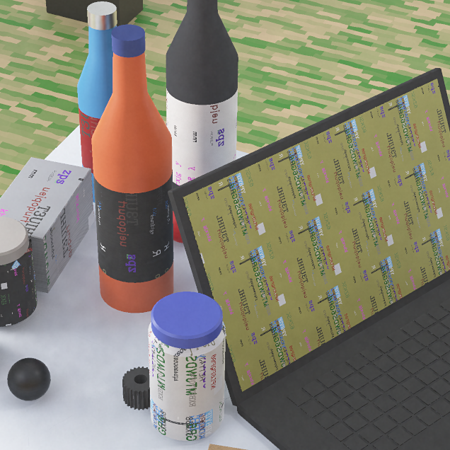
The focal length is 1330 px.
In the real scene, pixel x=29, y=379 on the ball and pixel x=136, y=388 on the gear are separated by 9.8 cm, point to point.
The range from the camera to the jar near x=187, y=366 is 114.4 cm.
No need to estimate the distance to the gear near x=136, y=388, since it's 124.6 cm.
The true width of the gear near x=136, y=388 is 2.5 cm.
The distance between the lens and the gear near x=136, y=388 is 124.6 cm.
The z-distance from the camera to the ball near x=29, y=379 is 123.5 cm.
